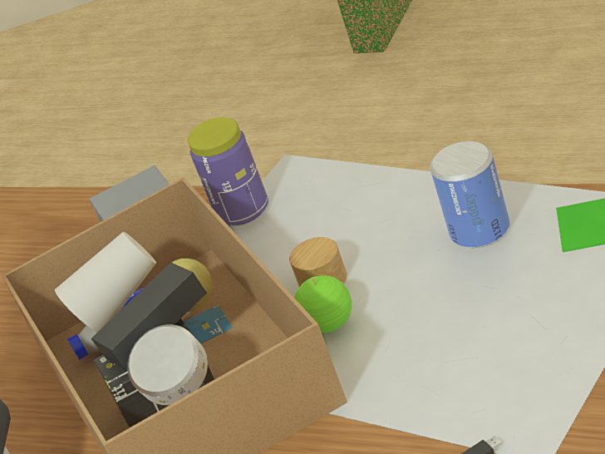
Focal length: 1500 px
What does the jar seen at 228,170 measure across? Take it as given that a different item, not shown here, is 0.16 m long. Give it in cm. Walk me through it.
Depth ≈ 194.8 cm
Opposite edges: (201, 181), (253, 161)
Span in the image = sqrt((253 - 201)^2 + (181 - 161)^2) = 56 px
Real span = depth * span in the image / focal length = 194.8 * 56 / 1500 = 7.3 cm
